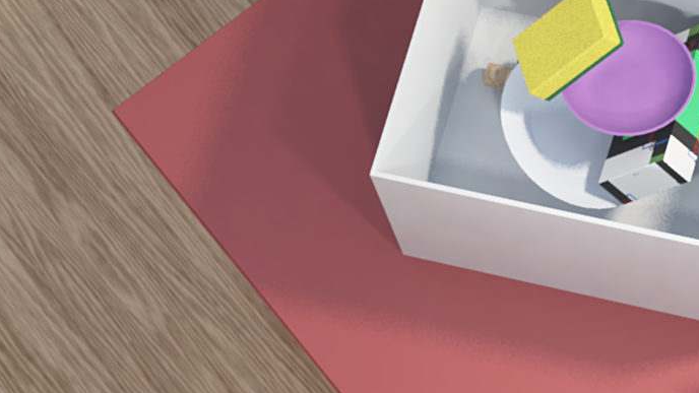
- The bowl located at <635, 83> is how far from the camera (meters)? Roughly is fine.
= 2.4
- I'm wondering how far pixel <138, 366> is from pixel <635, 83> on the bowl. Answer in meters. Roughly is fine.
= 1.1
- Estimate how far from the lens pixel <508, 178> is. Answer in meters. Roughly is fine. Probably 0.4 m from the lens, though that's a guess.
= 2.5
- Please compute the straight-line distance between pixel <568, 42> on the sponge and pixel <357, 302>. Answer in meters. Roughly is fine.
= 0.4
